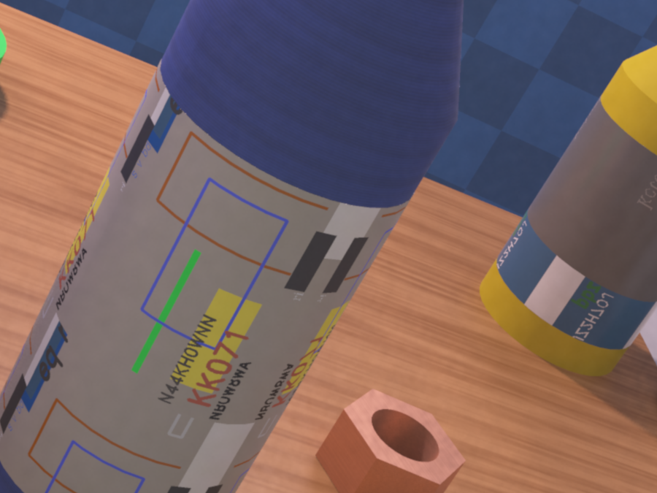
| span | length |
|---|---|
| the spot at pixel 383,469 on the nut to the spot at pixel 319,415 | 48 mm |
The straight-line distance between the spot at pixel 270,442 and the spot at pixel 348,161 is 169 mm.
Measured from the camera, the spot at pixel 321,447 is 471 mm away.
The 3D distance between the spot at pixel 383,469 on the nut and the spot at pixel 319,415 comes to 48 mm.
